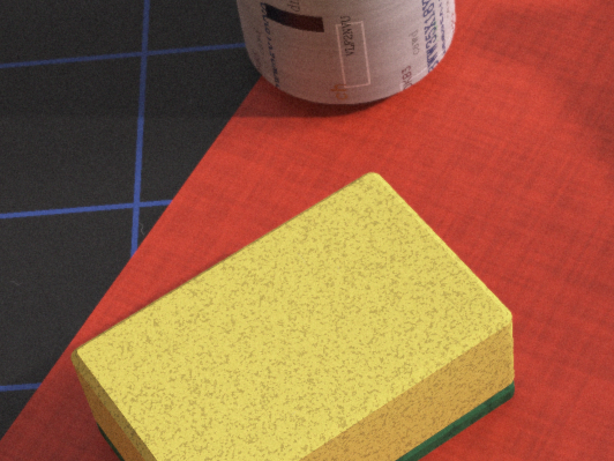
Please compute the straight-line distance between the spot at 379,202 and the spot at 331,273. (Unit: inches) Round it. They're about 1 inch apart.
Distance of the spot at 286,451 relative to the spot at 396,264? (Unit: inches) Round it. The distance is about 2 inches.
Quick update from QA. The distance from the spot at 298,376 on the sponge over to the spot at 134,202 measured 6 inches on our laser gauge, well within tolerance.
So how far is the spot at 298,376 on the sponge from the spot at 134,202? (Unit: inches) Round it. 6 inches, as you mentioned.
